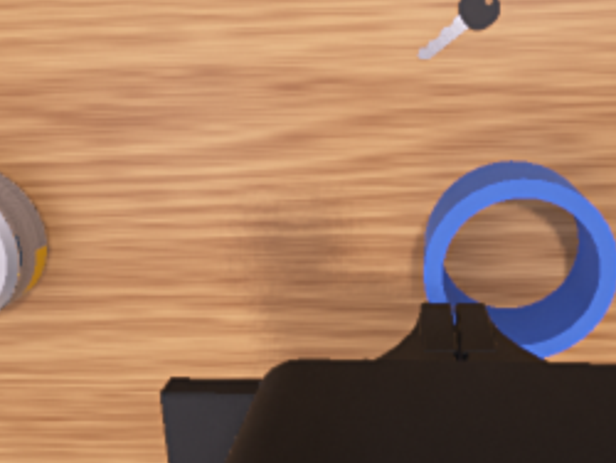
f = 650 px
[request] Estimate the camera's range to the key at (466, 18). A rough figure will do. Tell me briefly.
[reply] The depth of the key at (466, 18) is 32 centimetres.
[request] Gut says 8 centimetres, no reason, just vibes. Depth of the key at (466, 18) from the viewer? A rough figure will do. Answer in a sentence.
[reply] The camera is separated from the key at (466, 18) by 32 centimetres.
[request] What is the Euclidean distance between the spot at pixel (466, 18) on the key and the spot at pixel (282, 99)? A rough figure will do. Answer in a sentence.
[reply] From the spot at pixel (466, 18) on the key to the spot at pixel (282, 99) it is 10 centimetres.
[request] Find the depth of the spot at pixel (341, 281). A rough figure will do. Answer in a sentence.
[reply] The spot at pixel (341, 281) has a depth from the camera of 37 centimetres.
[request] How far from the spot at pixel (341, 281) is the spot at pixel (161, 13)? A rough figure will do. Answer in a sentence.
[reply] The segment joining the spot at pixel (161, 13) and the spot at pixel (341, 281) has a length of 17 centimetres.
